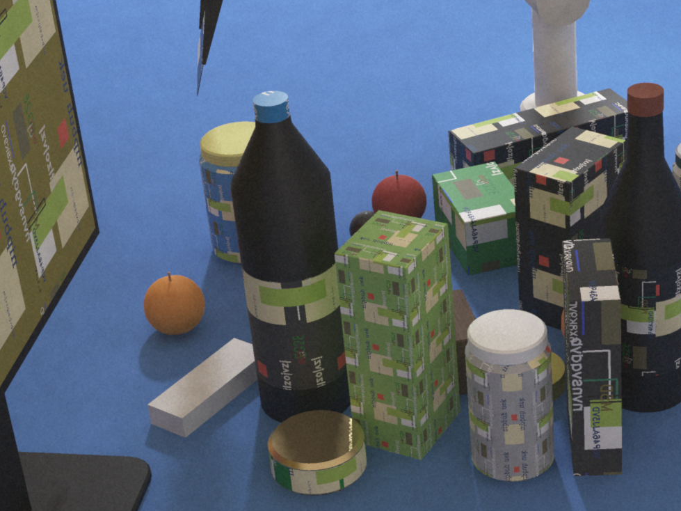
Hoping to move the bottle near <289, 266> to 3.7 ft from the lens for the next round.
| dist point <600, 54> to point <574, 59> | 0.8 ft |
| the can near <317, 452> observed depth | 4.8 ft |
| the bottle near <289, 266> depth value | 4.8 ft |
